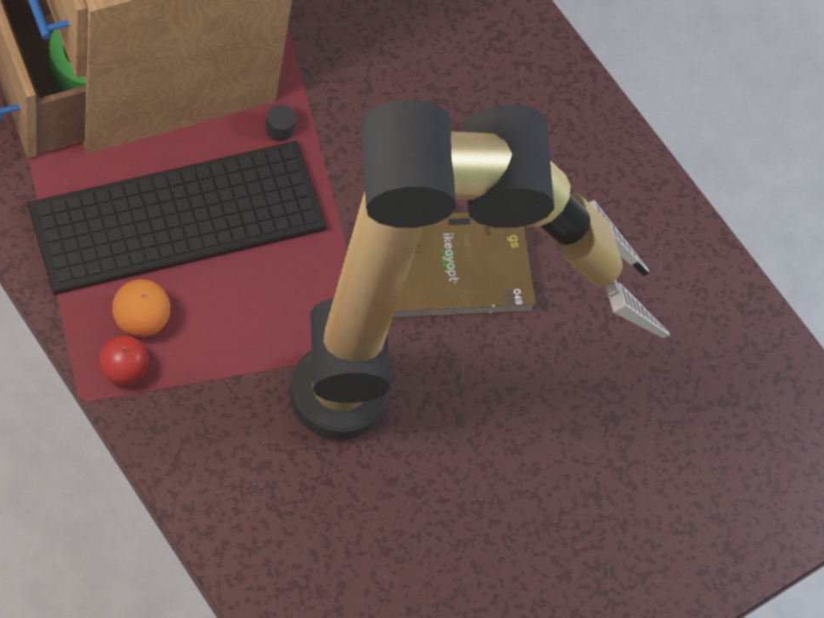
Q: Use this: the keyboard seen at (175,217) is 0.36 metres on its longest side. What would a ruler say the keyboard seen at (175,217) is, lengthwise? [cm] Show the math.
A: Physical size = 36.0 cm (given)
No estimate is needed, so the answer is 36.0 cm.
